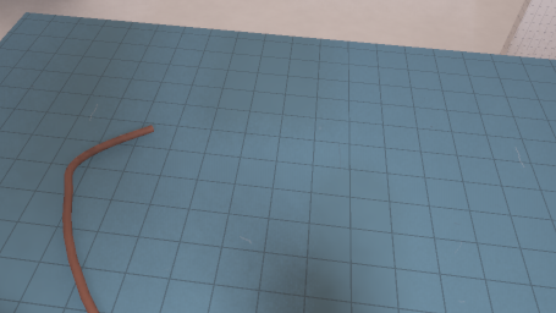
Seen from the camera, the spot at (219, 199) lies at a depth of 38 cm.
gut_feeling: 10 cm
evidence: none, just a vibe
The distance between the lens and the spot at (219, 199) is 38 cm.
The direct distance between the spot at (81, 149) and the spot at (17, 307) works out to 15 cm.
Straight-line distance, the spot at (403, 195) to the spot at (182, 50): 29 cm.
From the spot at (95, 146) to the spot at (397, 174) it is 26 cm.
